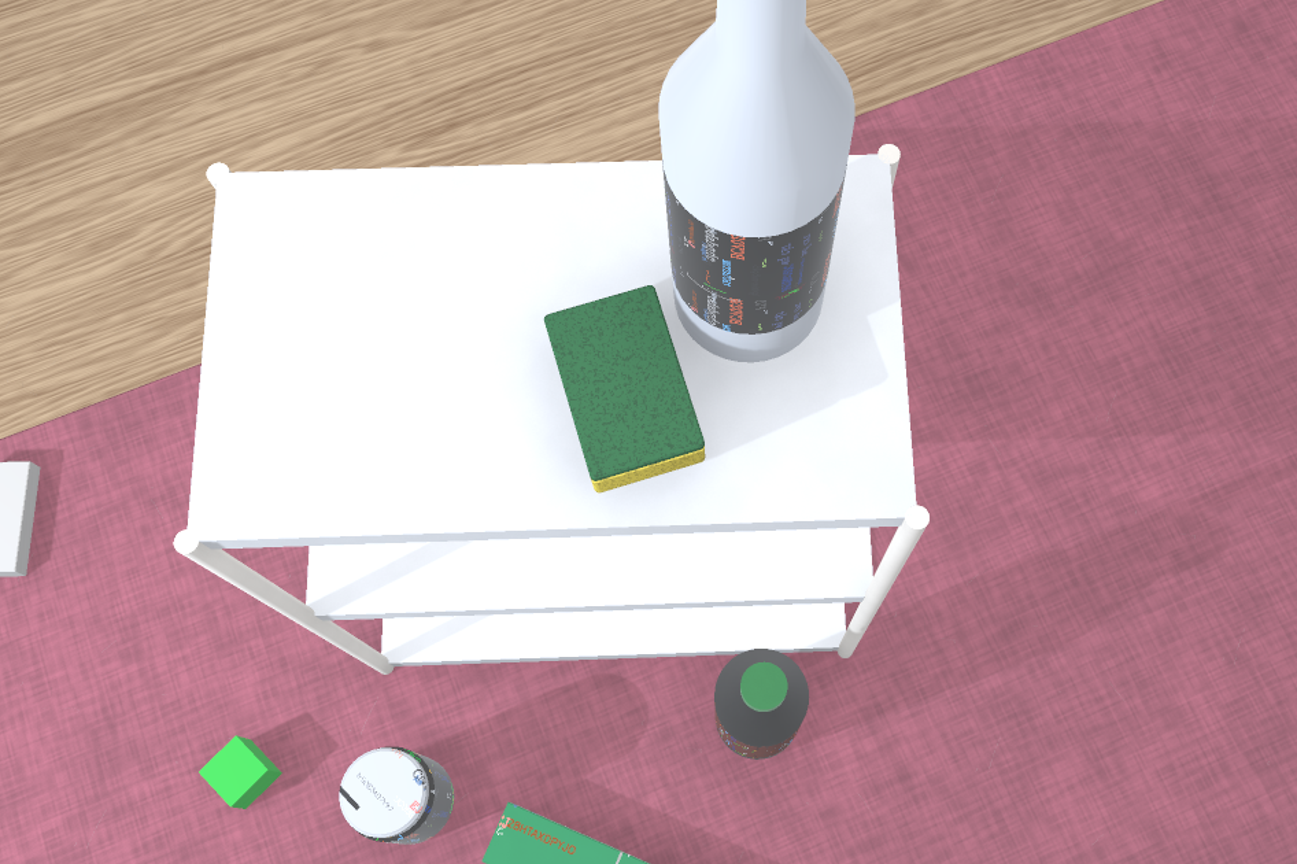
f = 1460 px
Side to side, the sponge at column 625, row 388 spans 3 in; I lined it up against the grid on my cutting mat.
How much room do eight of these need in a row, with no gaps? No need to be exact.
24 in
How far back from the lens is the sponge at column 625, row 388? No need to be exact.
About 38 in
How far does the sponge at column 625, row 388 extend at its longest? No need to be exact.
About 5 in
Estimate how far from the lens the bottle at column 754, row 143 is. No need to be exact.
About 29 in
